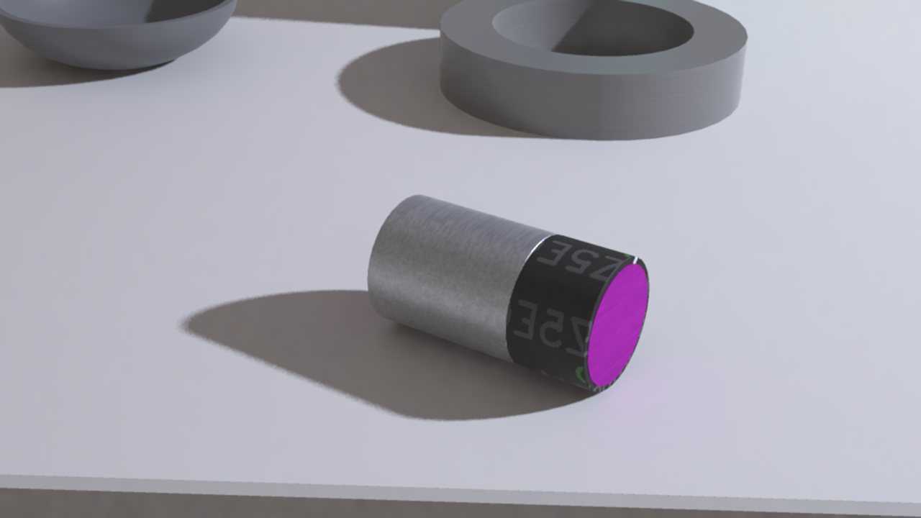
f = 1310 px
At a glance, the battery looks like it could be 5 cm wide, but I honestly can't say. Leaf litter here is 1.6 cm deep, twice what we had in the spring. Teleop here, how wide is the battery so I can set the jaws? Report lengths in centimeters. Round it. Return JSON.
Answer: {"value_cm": 3}
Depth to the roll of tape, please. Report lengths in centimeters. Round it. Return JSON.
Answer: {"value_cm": 44}
